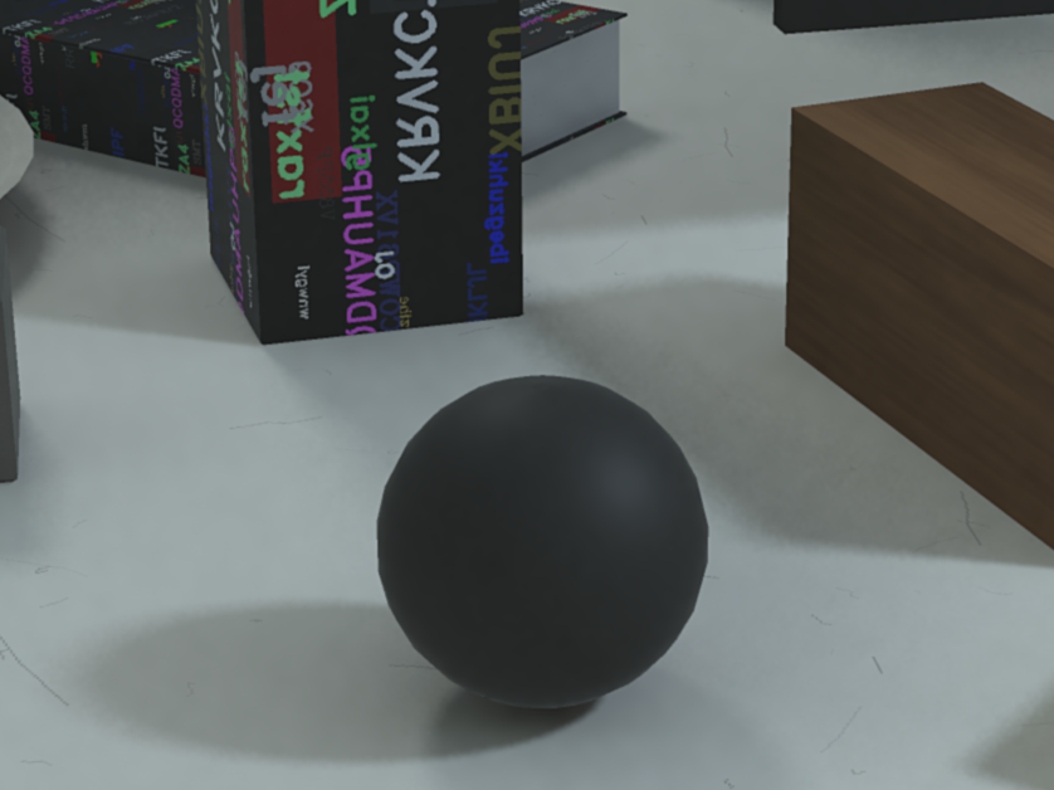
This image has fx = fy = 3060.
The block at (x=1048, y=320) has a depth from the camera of 67 cm.
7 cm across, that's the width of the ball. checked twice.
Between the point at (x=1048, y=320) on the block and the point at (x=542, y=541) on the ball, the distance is 16 cm.
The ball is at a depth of 63 cm.
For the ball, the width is 7 cm.
